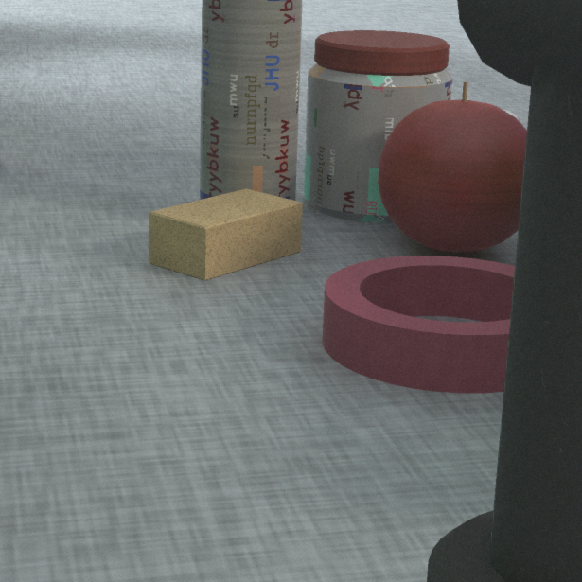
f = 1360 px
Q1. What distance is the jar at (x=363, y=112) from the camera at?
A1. The z-distance from the camera to the jar at (x=363, y=112) is 73.8 cm.

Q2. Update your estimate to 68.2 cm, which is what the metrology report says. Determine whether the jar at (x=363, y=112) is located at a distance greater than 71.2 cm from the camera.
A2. no

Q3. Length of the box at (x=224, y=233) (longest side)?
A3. The longest visible dimension of the box at (x=224, y=233) is 7.5 cm.

